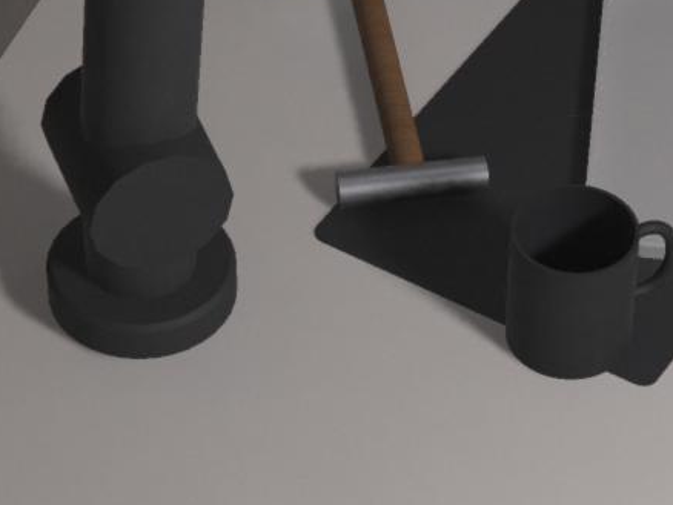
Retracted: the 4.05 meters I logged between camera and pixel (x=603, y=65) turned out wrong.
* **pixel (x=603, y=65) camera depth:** 2.9 meters
